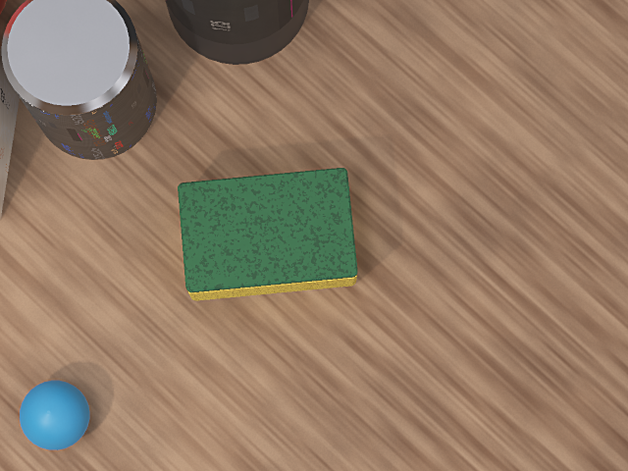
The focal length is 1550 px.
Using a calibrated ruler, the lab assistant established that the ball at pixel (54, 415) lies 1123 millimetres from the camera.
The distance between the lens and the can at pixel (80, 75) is 1077 millimetres.
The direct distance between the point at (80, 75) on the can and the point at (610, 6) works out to 434 millimetres.
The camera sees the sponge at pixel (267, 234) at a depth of 1151 millimetres.
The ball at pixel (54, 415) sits 1123 millimetres from the camera.
